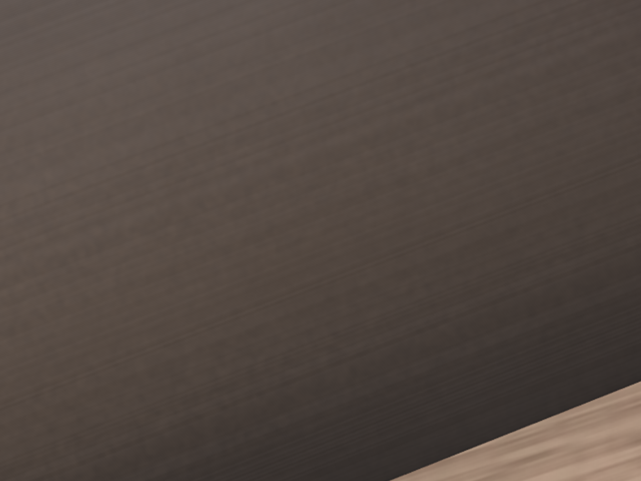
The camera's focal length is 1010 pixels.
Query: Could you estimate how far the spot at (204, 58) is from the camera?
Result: 18.3 centimetres
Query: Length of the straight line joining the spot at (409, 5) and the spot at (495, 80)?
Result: 2.6 centimetres
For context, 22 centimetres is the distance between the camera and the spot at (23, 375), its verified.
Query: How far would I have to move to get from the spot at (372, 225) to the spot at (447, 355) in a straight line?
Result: 4.7 centimetres
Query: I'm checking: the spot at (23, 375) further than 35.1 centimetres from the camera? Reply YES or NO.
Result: NO
